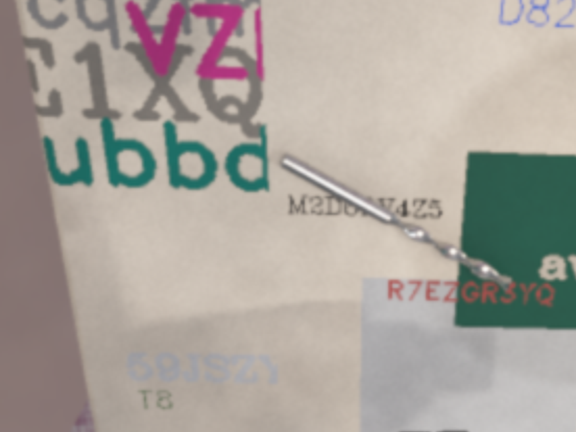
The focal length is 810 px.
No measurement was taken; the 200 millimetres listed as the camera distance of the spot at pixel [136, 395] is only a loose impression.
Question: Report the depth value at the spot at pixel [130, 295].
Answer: 217 millimetres

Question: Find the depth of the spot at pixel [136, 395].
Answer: 230 millimetres

